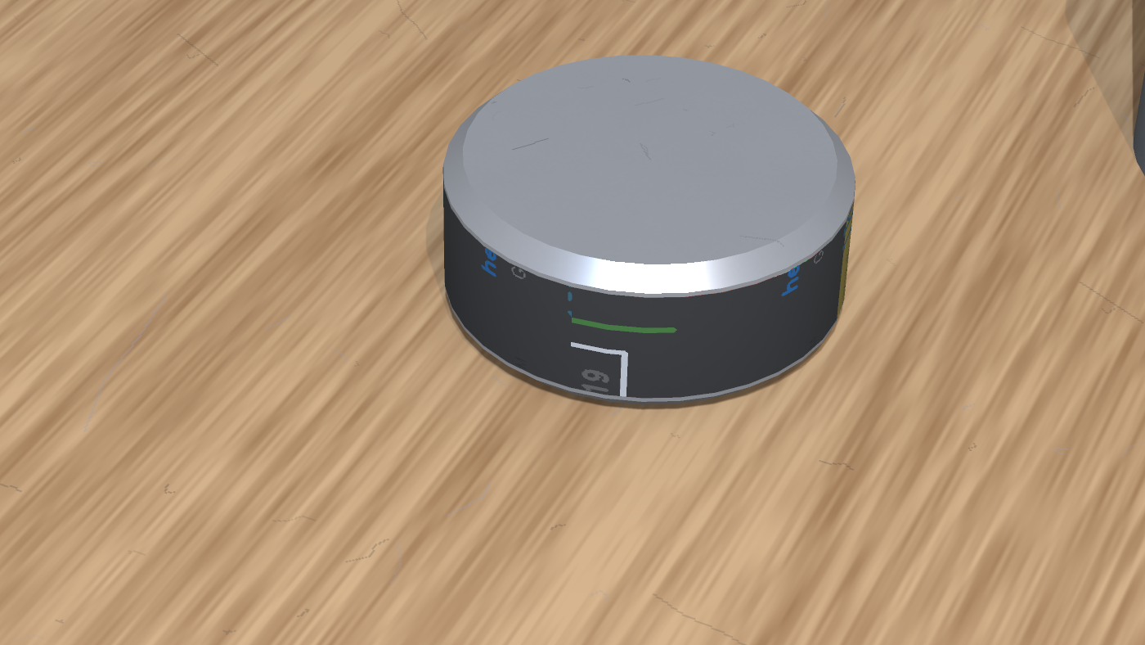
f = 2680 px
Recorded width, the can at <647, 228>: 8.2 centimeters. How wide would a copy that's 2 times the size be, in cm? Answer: 16.4 centimeters
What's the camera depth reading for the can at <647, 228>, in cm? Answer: 52.6 centimeters
